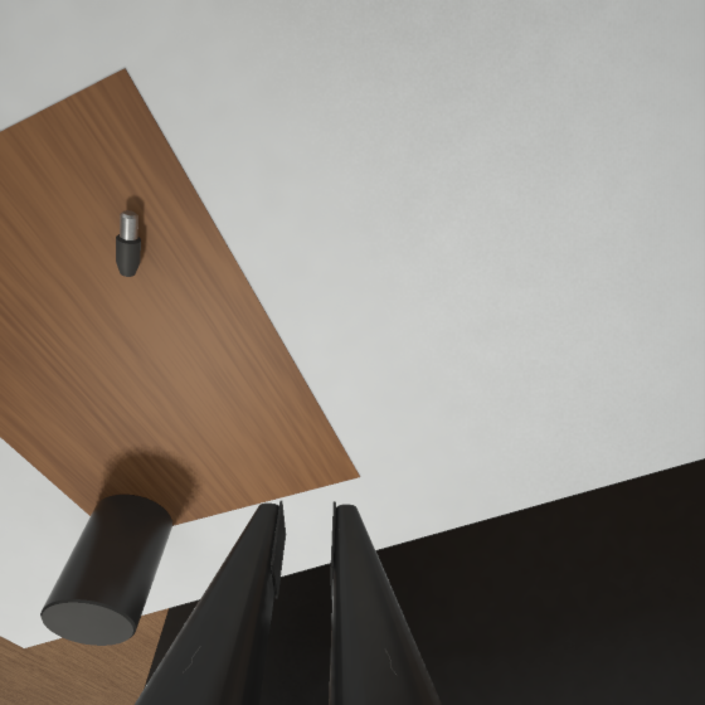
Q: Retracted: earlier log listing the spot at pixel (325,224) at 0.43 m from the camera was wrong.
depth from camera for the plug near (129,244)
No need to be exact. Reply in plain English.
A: 0.25 m.
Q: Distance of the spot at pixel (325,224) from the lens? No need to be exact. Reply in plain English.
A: The camera is 0.25 m from the spot at pixel (325,224).
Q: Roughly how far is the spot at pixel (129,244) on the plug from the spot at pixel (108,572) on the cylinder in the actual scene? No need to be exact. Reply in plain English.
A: I'd say 0.22 m.
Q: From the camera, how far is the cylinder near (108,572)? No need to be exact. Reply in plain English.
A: The camera is 0.33 m from the cylinder near (108,572).
